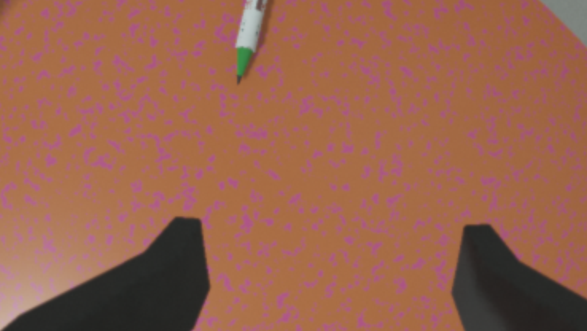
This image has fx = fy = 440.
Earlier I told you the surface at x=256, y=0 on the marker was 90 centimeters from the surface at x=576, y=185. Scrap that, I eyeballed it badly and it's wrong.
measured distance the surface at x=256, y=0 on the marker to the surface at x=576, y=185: 40 centimeters
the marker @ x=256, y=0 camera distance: 35 centimeters
